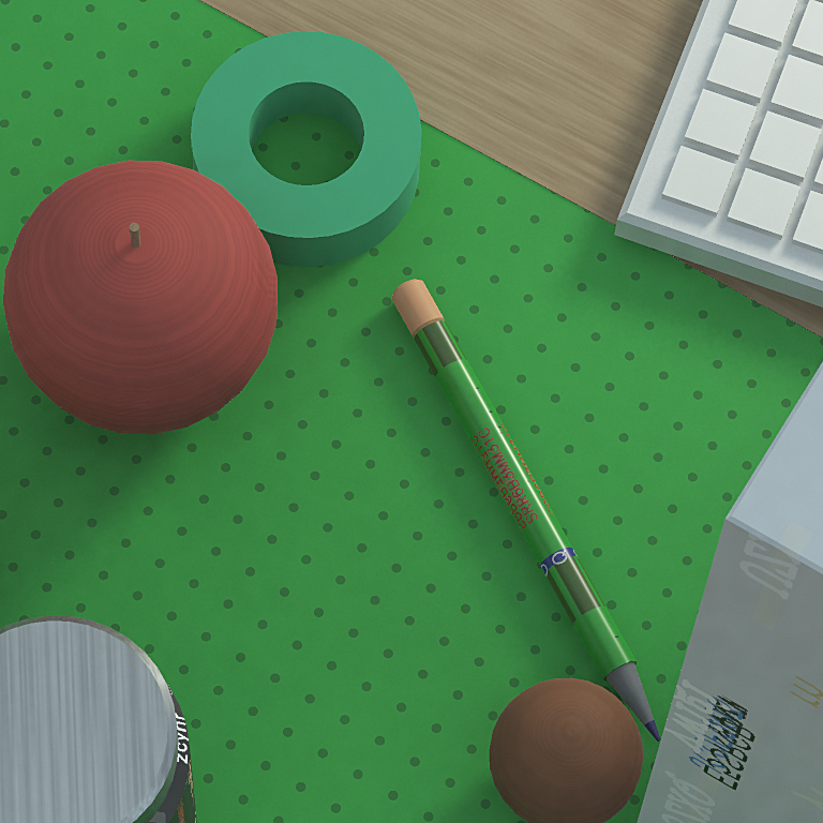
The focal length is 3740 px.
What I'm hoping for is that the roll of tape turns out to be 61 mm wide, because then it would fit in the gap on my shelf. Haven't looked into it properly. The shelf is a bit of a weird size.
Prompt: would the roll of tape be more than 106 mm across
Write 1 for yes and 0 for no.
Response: 0

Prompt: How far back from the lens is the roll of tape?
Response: 1043 mm

